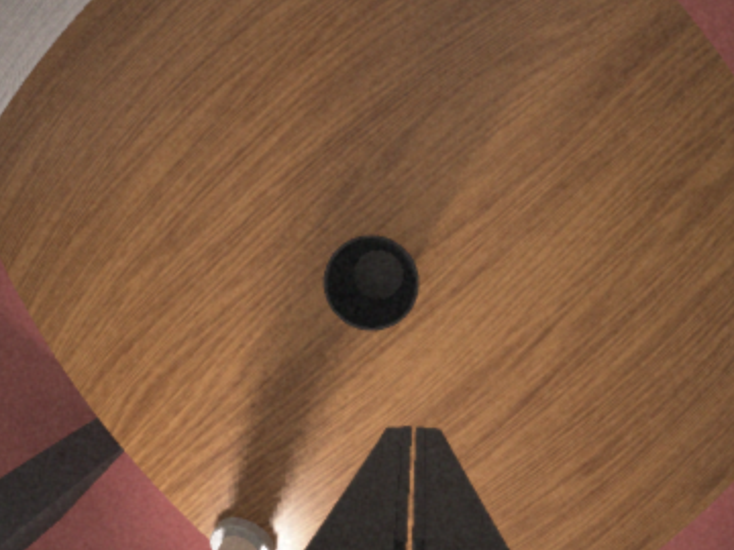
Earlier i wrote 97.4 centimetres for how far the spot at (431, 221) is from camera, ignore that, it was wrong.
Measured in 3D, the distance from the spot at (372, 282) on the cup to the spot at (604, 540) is 48.5 centimetres.
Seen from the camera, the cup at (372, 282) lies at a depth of 47.1 centimetres.
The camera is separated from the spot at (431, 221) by 46.3 centimetres.
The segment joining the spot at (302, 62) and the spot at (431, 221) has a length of 23.4 centimetres.
